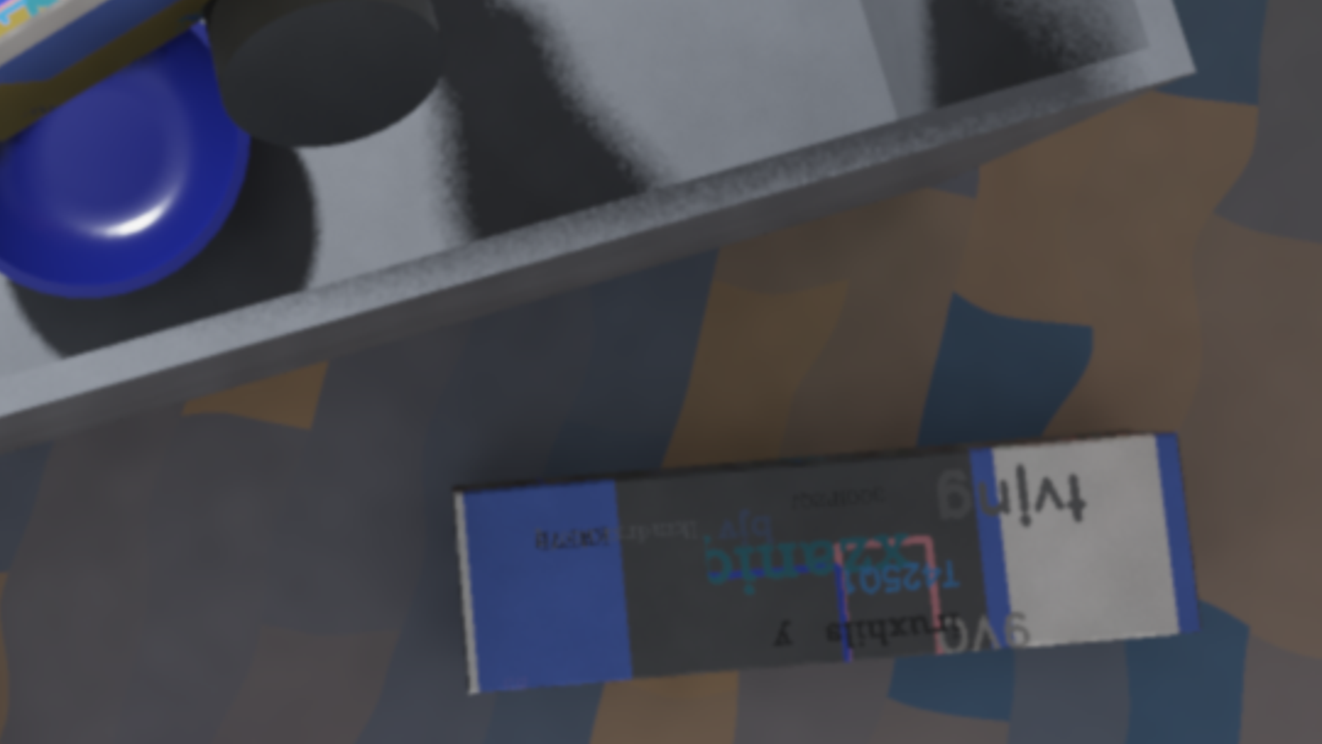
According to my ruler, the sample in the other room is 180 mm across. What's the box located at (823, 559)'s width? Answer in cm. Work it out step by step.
Distance ~ 44.2 cm
Endpoints: (817, 457), (834, 662)
Size in the image = sqrt((834 - 817)**2 + (662 - 457)**2) = 206 px
Focal length ~ 1830 px
Actual size = distance * size in the image / focal length = 44.2 * 206 / 1830 = 5.0 cm
